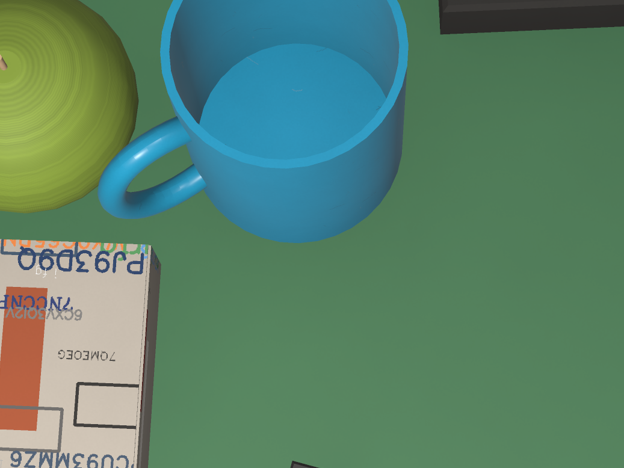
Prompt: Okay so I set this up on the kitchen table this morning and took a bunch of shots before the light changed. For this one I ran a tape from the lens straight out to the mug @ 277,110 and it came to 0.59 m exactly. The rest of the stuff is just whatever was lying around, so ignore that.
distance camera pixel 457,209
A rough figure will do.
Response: The depth is 0.58 m.

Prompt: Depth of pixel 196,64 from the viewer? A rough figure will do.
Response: 0.56 m.

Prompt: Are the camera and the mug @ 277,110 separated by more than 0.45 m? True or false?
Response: true

